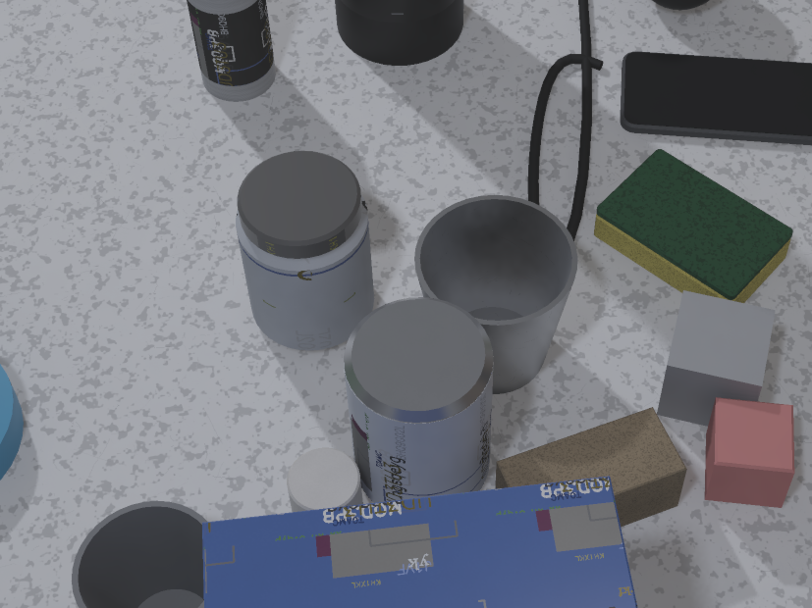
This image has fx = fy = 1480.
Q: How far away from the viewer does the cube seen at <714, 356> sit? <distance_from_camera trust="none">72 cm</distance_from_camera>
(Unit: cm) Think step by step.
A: True size: about 7.2 cm
Opposite edges: (703, 425), (730, 300)
Size in pixels = sqrt((730 - 703)^2 + (425 - 300)^2) = 128 px
Distance = focal length * true size / size in pixels = 1480 * 7.2 / 128 = 83.2 cm
